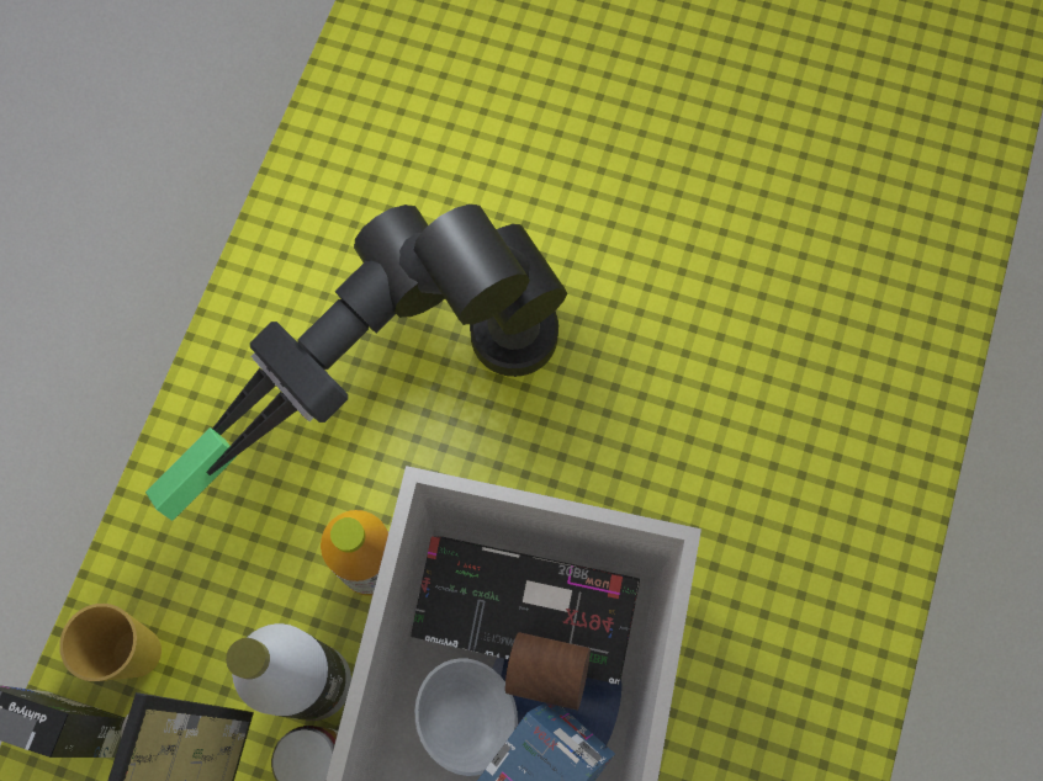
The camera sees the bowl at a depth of 102cm.
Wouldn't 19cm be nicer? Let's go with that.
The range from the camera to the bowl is 102cm.
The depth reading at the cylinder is 96cm.
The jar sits 102cm from the camera.
